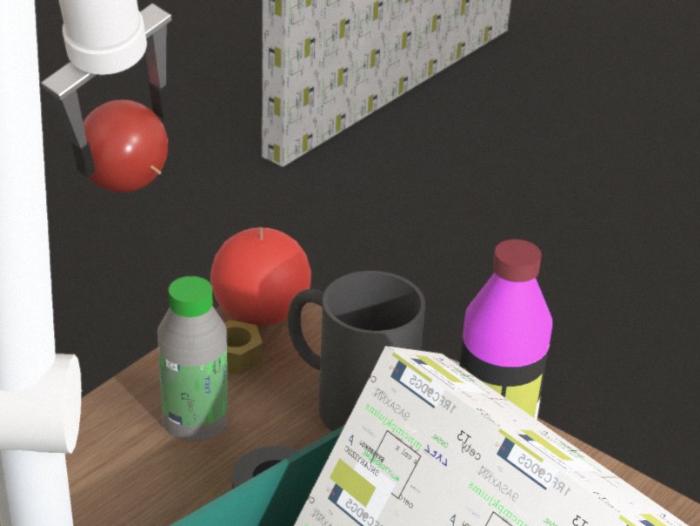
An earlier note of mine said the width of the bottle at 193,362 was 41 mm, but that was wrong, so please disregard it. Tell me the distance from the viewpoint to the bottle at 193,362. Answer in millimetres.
Close to 1002 mm.
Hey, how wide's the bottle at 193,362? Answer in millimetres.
Something like 47 mm.
